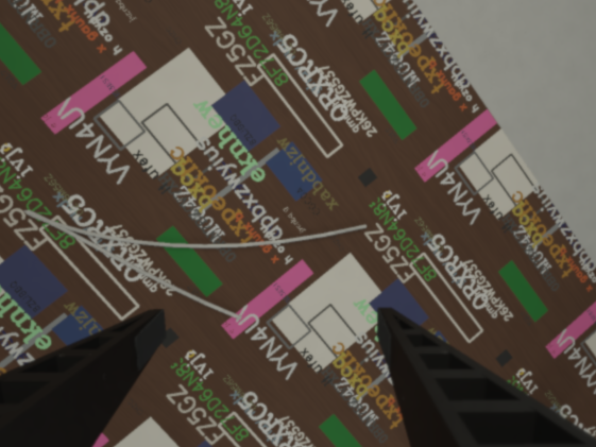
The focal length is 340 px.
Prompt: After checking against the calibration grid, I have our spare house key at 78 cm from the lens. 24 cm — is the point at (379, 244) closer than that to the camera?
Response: Nope

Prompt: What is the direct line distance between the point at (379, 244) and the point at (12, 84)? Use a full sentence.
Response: The distance from the point at (379, 244) to the point at (12, 84) is 39 cm.

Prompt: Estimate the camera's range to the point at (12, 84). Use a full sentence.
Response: The depth of the point at (12, 84) is 34 cm.

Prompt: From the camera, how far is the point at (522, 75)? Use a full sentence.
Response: The point at (522, 75) has a depth from the camera of 125 cm.

